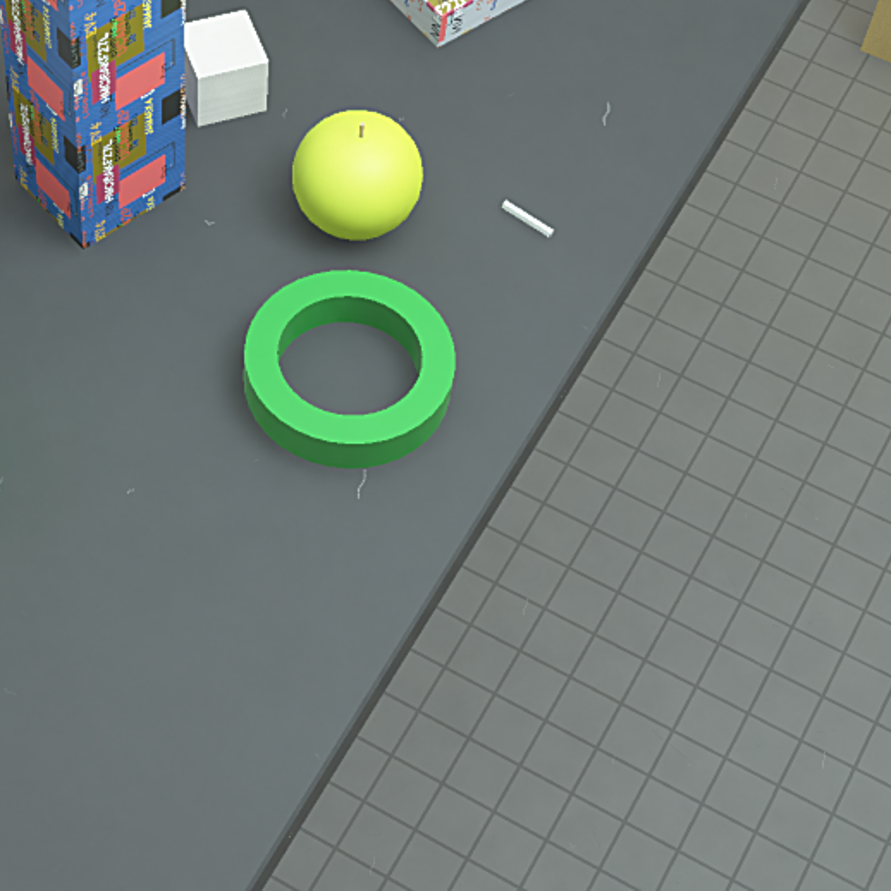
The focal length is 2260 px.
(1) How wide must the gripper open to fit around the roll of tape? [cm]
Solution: Around 10.7 centimetres across.
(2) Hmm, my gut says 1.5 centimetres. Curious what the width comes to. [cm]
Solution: Around 10.7 centimetres, I'd say.
